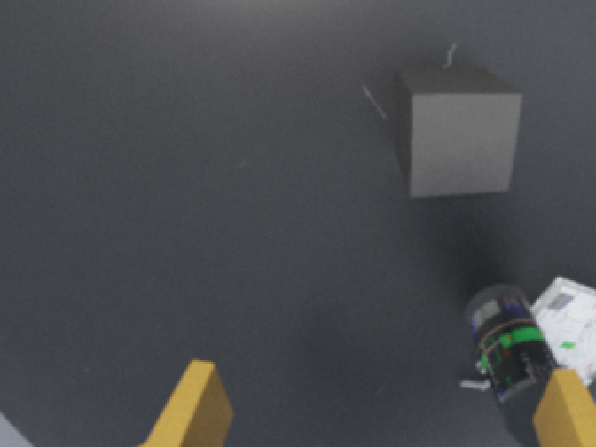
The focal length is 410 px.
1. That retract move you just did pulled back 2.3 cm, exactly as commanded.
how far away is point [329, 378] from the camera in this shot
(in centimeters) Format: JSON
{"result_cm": 38}
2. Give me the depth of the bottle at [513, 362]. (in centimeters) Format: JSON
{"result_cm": 24}
